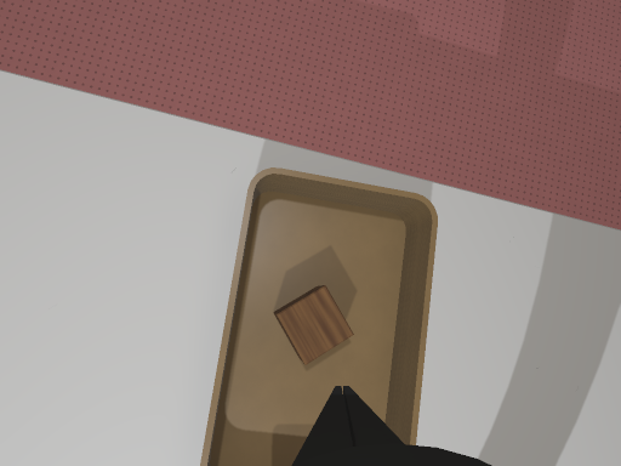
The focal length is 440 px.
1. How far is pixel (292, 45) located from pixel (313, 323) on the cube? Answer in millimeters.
1144 mm
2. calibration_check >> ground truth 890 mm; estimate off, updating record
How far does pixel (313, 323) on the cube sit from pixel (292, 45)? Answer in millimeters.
890 mm
